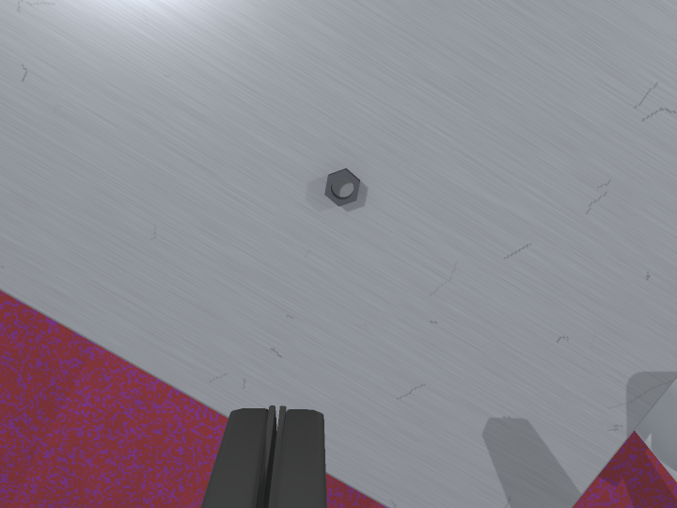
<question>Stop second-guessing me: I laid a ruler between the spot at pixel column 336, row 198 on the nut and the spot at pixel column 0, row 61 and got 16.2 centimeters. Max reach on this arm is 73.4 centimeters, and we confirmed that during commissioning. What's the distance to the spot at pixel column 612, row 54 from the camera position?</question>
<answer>approximately 26.1 centimeters</answer>
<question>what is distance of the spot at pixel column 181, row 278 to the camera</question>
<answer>approximately 29.4 centimeters</answer>
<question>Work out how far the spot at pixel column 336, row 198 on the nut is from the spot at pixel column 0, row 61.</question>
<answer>16.2 centimeters</answer>
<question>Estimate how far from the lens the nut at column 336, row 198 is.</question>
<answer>approximately 27.4 centimeters</answer>
